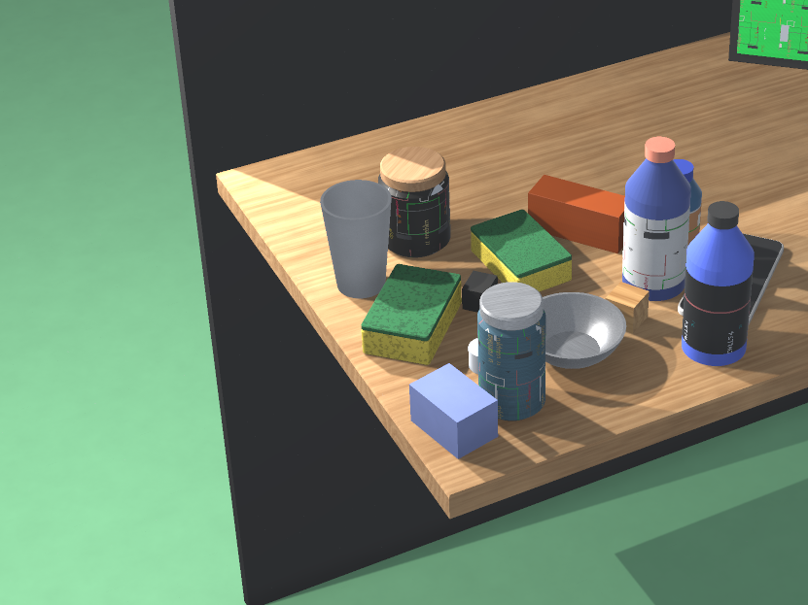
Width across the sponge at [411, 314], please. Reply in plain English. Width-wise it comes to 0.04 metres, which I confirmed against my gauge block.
0.04 metres
